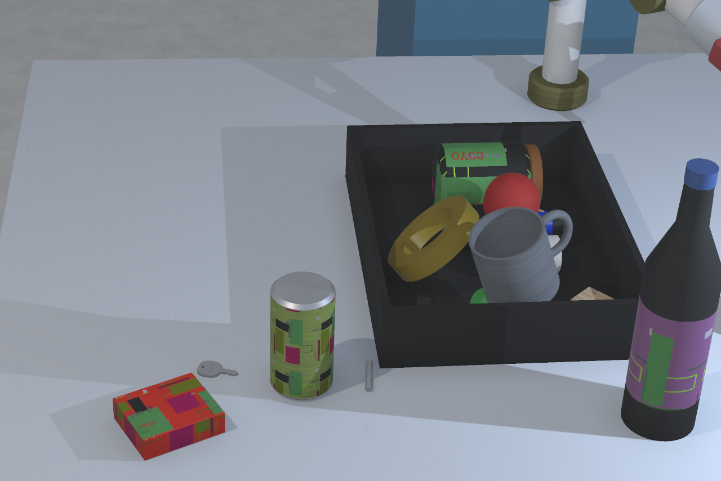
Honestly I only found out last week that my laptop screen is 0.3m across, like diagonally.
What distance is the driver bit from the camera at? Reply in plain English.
In camera coordinates, the driver bit has a depth of 1.63m.
